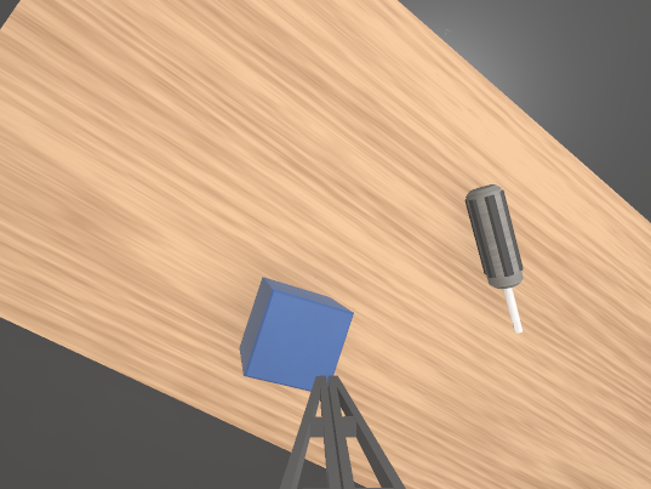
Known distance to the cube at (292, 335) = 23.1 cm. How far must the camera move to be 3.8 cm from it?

19.3 cm

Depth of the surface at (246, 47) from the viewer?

27.1 cm

